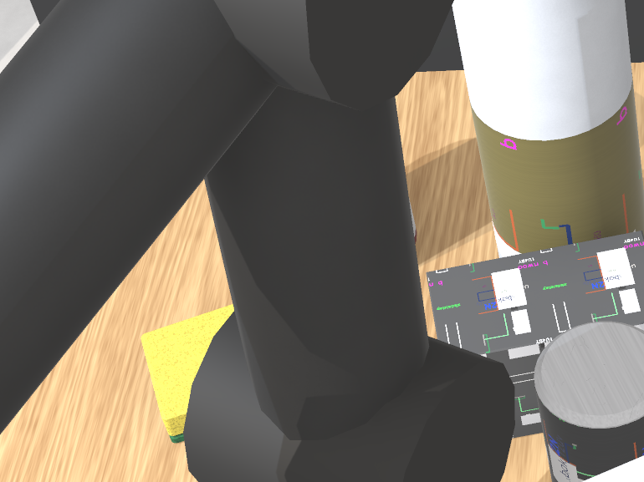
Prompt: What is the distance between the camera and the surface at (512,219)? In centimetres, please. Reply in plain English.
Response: The distance between the lens and the surface at (512,219) is 102 cm.

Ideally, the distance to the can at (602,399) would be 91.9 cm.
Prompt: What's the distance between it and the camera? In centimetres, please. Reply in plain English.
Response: The distance from the camera to the can at (602,399) is 87.9 cm.

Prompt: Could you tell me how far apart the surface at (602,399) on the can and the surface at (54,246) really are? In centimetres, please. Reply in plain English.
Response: The distance from the surface at (602,399) on the can to the surface at (54,246) is 36.7 cm.

